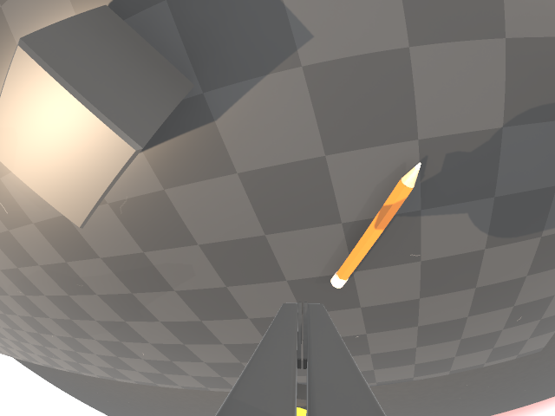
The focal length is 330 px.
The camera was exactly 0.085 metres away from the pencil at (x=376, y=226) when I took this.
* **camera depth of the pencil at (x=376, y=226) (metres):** 0.085
